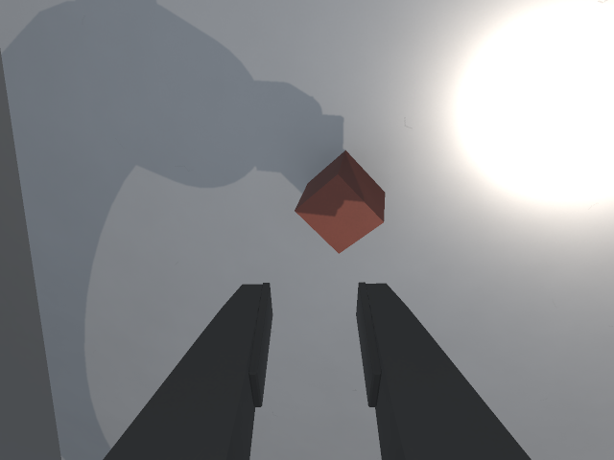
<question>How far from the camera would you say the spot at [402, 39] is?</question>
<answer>16 cm.</answer>
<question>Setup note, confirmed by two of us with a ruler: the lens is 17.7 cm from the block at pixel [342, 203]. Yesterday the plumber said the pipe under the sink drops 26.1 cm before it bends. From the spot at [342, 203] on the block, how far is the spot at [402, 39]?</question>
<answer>7.8 cm.</answer>
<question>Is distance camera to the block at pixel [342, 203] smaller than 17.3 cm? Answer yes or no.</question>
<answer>No.</answer>
